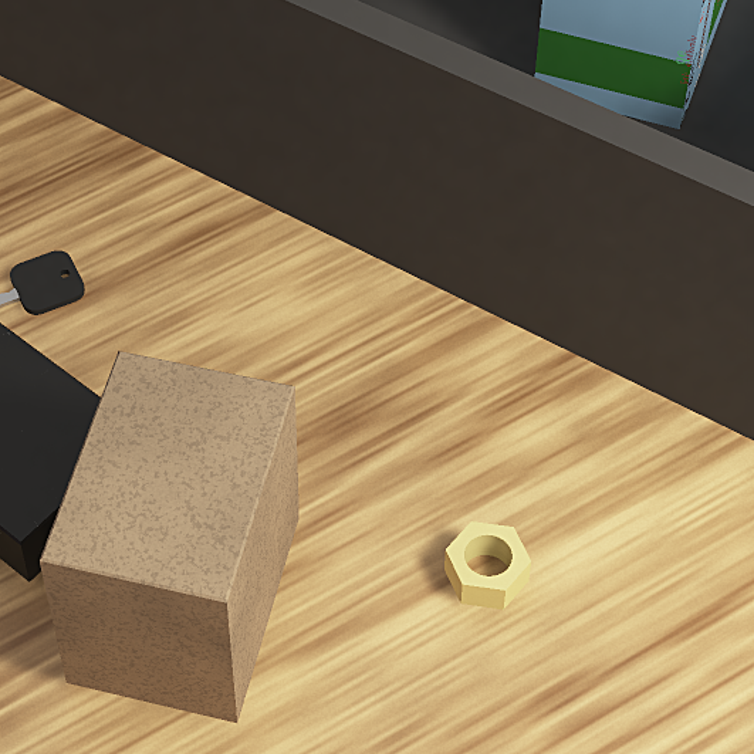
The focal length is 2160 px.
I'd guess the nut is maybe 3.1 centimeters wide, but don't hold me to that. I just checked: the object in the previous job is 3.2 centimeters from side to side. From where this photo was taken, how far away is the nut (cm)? Approx. 75.8 centimeters
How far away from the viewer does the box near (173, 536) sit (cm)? Approx. 67.9 centimeters
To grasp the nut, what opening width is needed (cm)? Approx. 2.9 centimeters
